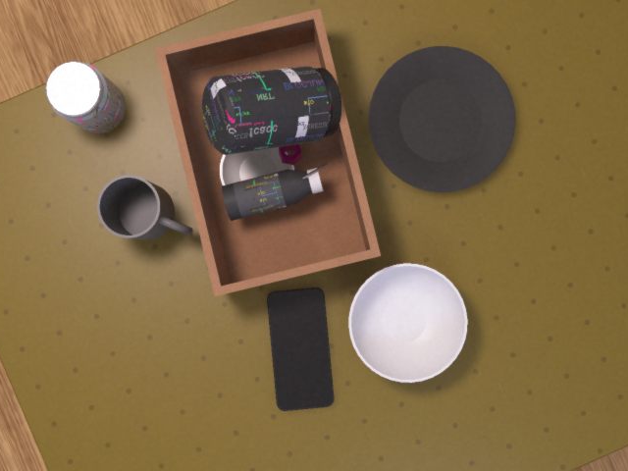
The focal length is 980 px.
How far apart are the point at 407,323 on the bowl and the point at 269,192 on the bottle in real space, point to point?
250 millimetres
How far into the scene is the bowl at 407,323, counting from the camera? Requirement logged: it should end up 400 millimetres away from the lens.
1263 millimetres
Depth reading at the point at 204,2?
1935 millimetres
